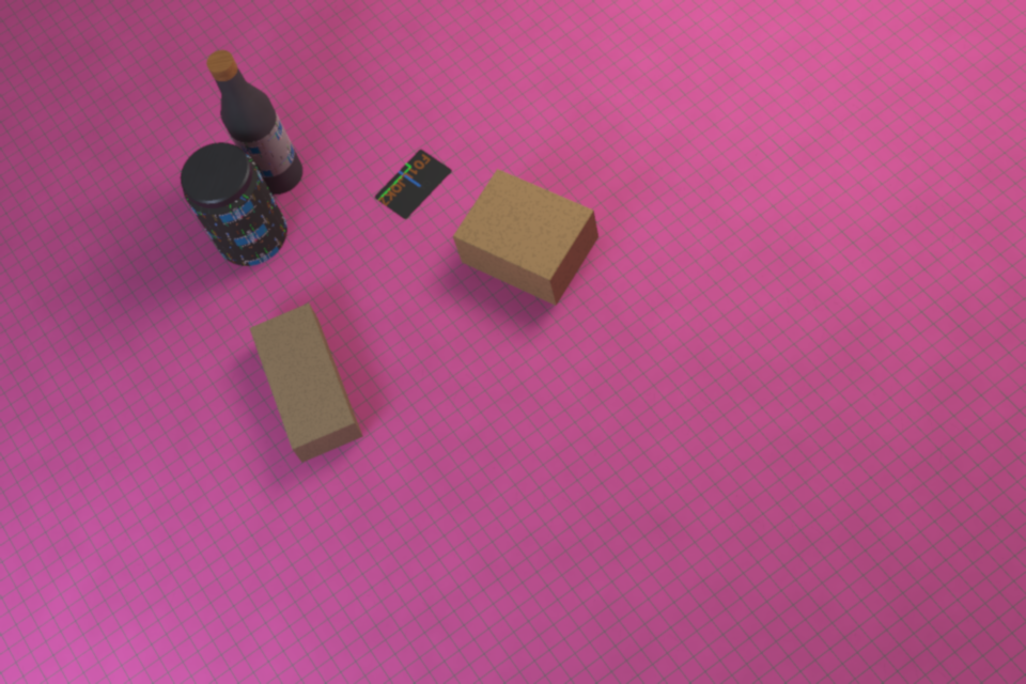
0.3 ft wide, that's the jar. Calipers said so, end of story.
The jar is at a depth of 5.9 ft.
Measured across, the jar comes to 0.3 ft.
